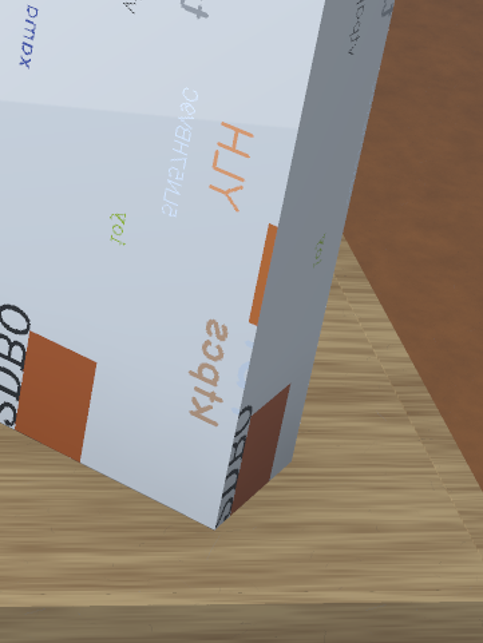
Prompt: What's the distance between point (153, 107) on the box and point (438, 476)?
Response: 13.1 cm.

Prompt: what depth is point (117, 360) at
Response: 52.1 cm.

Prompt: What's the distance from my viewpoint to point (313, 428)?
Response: 57 cm.

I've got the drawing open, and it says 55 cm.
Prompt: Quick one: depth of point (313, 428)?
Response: 55 cm.

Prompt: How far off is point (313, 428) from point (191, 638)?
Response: 7.9 cm.

